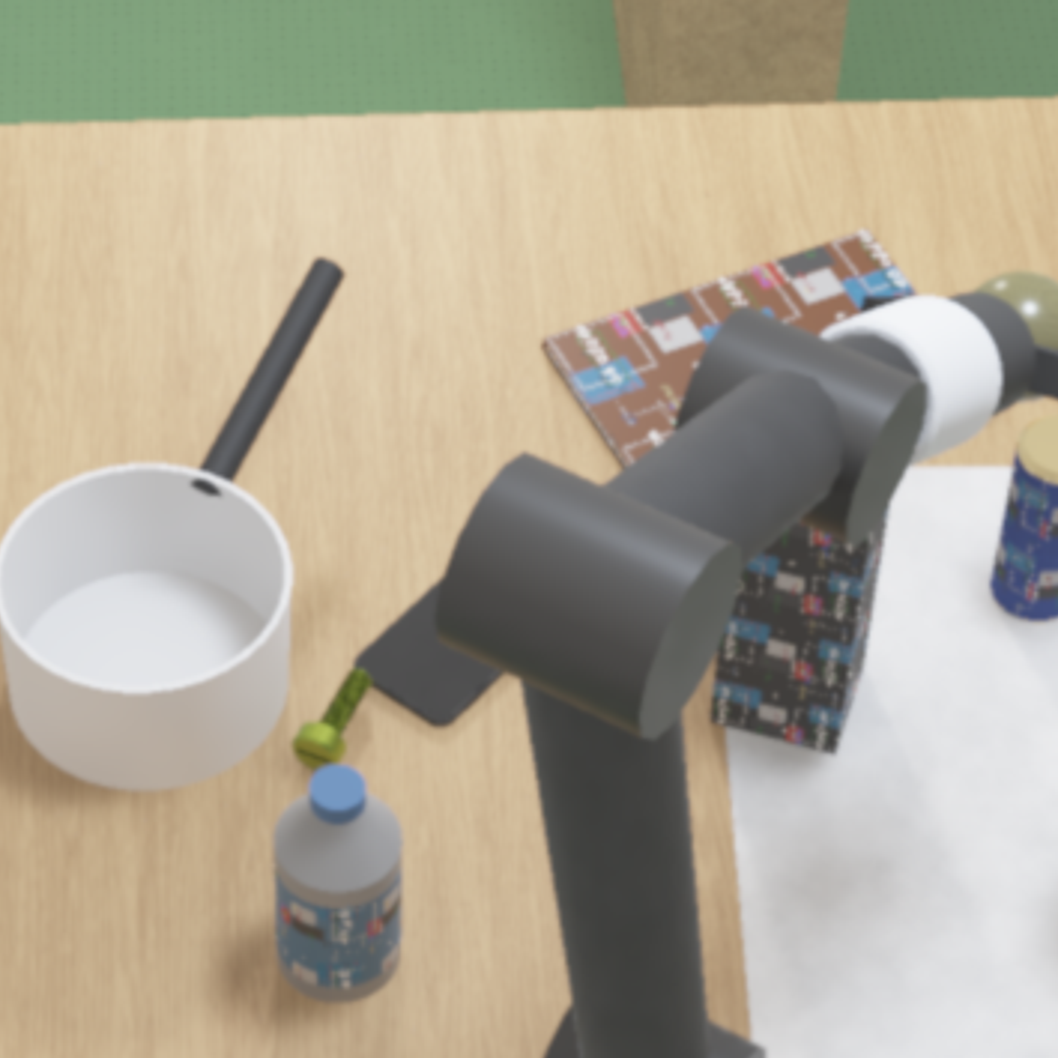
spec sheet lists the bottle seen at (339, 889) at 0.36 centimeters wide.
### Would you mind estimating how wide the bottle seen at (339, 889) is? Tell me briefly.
Roughly 7 centimeters. The 0.36 centimeters figure must have the wrong number or unit.

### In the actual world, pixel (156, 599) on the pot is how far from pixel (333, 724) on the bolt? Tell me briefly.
About 15 centimeters.

